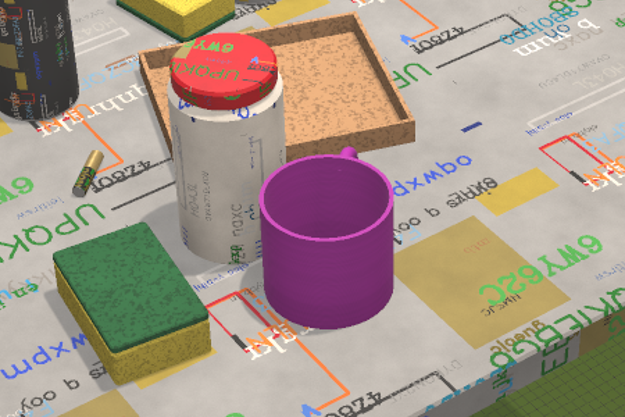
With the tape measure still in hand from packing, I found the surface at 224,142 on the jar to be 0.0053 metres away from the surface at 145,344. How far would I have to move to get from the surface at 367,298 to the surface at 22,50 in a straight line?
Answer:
About 0.34 metres.
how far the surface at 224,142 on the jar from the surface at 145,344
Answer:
Roughly 0.14 metres. The 0.0053 metres figure must have the wrong number or unit.
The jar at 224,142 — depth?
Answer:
About 1.25 metres.
